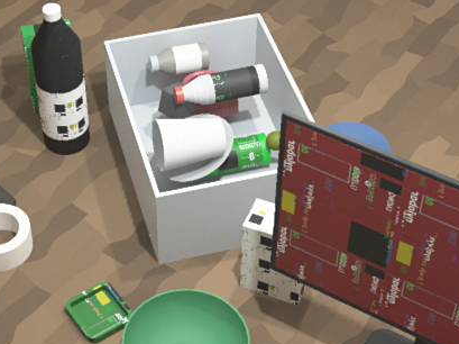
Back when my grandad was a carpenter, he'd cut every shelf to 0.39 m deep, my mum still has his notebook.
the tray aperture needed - 0.09 m
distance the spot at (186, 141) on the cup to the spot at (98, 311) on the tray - 0.32 m
